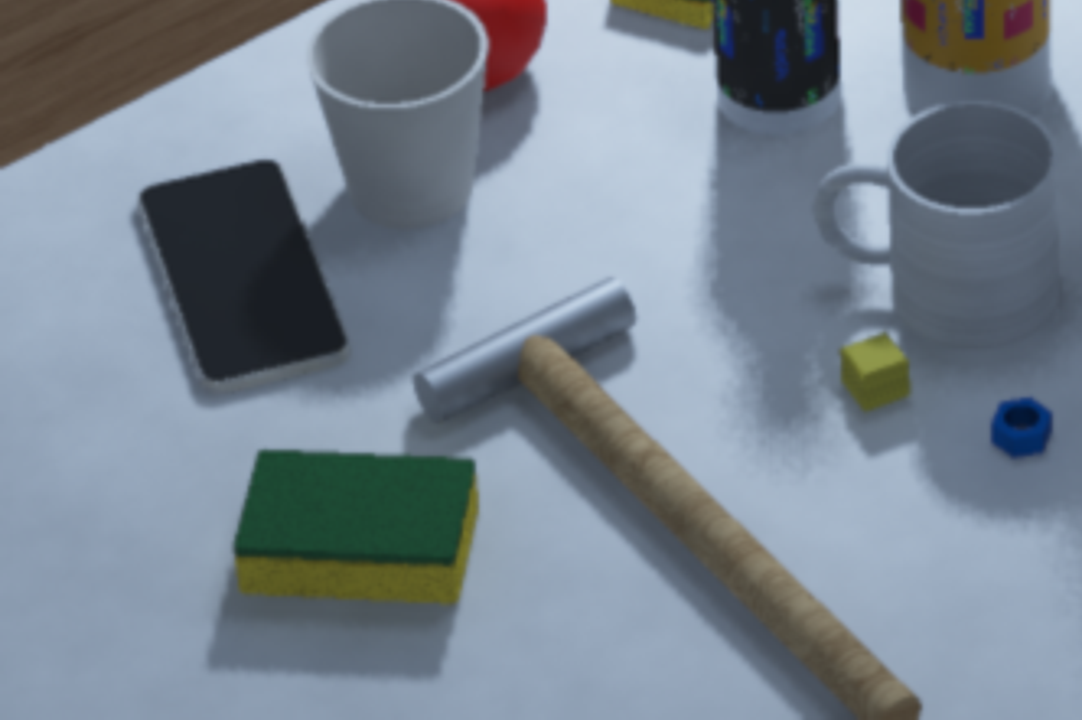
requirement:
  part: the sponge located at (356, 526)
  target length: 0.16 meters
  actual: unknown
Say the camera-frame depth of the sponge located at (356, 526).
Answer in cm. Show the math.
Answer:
Physical size ≈ 10.7 cm
Opposite edges: (240, 520), (475, 531)
Size in the image = sqrt((475 - 240)^2 + (531 - 520)^2) = 235 px
Focal length ≈ 5550 px
Depth = focal length * physical size / size in the image = 5550 * 10.7 / 235 = 252.7 cm
